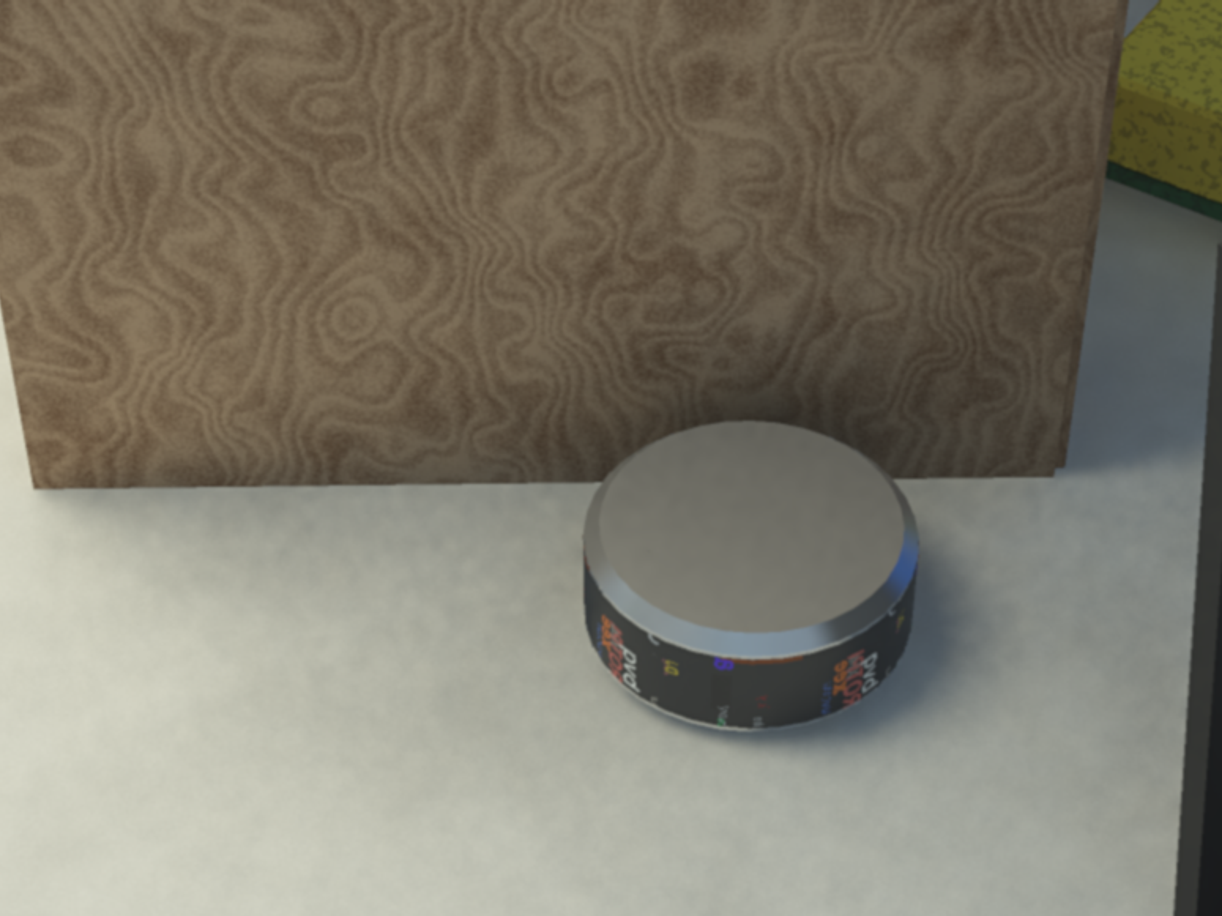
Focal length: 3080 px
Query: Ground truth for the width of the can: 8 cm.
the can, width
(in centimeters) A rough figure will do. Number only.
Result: 8
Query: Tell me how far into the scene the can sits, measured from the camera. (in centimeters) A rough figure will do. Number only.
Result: 74
